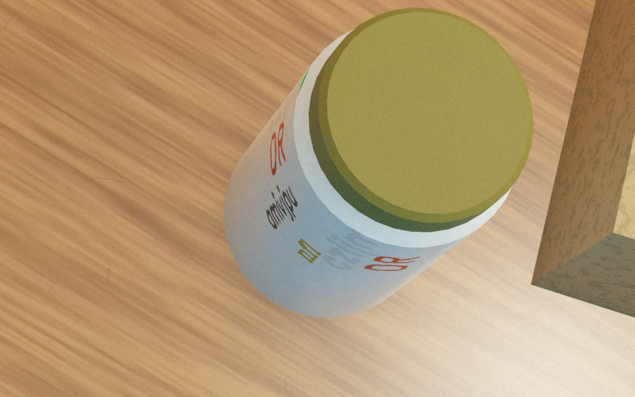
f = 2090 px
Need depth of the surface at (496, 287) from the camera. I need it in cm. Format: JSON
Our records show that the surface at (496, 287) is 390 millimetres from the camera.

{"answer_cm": 39}

